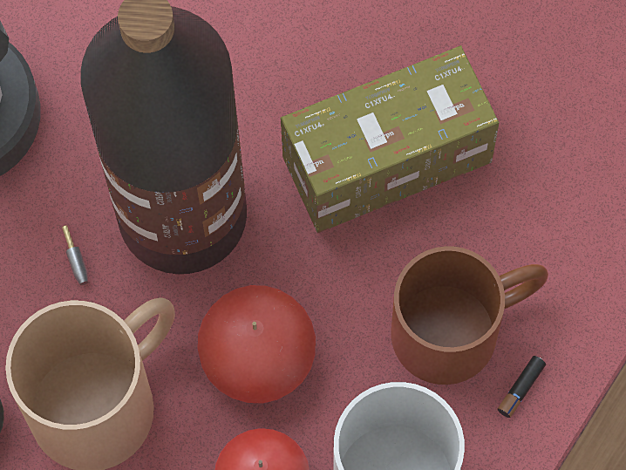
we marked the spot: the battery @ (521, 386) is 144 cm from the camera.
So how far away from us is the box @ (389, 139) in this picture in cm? 143
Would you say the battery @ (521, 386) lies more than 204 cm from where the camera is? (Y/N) N
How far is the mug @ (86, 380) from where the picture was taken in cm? 145
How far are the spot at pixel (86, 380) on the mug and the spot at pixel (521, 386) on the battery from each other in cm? 29
